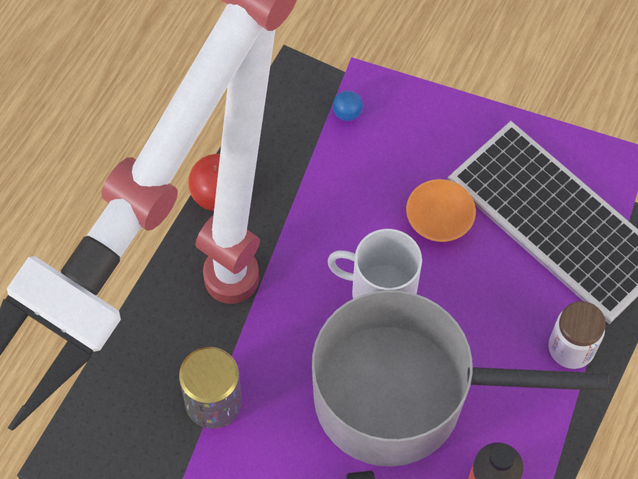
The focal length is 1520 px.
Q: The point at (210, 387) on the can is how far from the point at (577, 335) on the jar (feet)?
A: 1.5 feet
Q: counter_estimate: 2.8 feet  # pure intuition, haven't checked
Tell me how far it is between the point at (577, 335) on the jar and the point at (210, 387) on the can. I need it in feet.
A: 1.5 feet
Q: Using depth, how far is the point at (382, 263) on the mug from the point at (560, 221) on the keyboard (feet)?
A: 0.8 feet
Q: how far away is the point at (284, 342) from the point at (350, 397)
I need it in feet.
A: 0.4 feet
